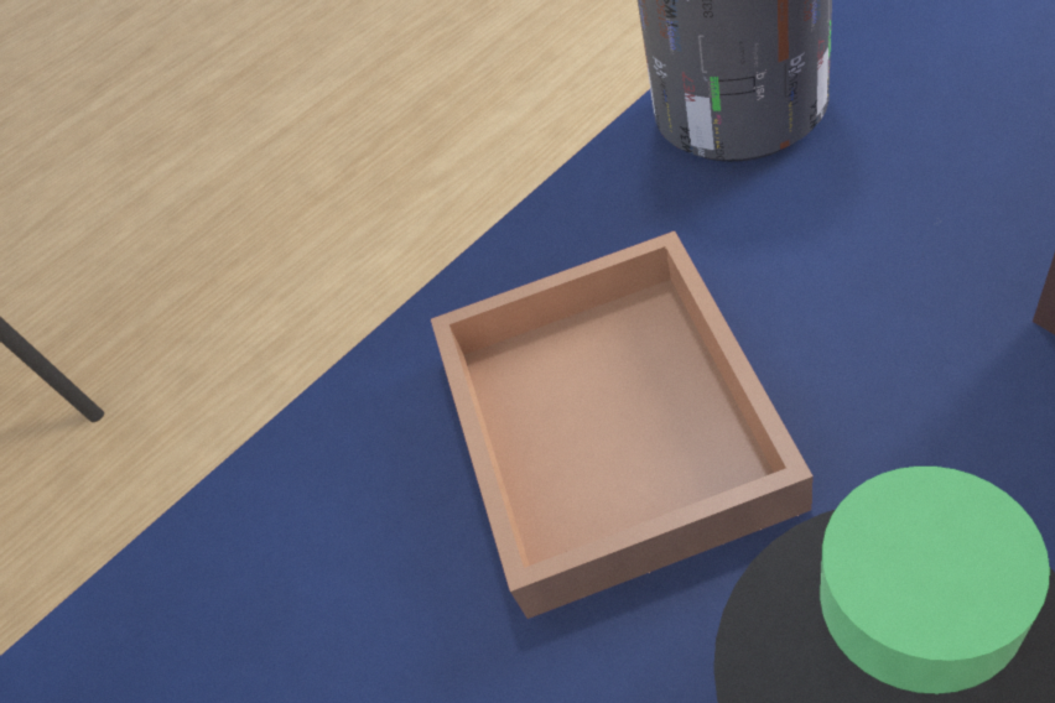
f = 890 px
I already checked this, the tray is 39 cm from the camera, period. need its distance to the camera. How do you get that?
Depth = 39.0 cm (from the question)
No estimate is needed, so the answer is 39.0 cm.
